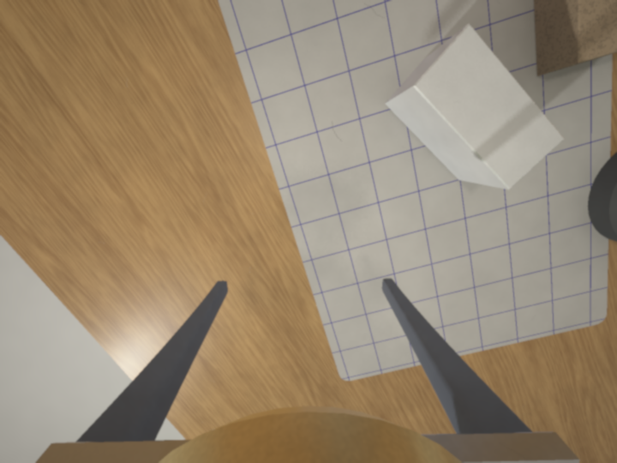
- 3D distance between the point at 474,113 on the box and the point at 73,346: 1.615 metres
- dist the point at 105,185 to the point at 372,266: 0.236 metres
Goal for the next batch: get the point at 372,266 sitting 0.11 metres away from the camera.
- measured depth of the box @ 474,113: 0.152 metres
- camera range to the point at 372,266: 0.243 metres
